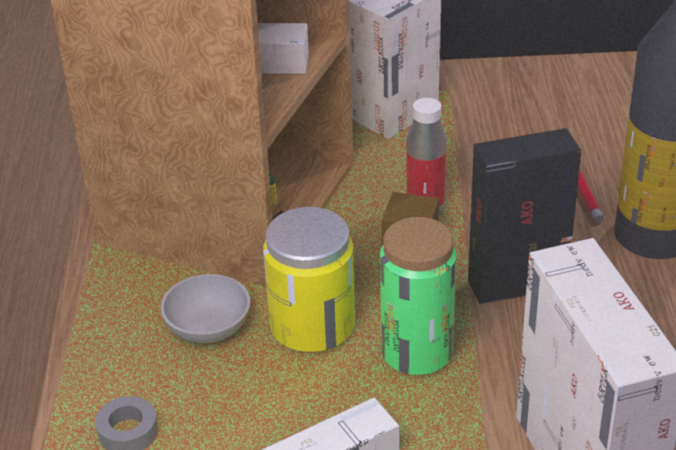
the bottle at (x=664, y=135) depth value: 134.7 cm.
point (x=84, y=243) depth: 149.5 cm.
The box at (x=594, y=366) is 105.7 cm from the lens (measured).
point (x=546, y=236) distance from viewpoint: 135.9 cm.
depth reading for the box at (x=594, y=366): 105.7 cm.
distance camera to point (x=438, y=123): 144.1 cm.
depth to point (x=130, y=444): 124.3 cm.
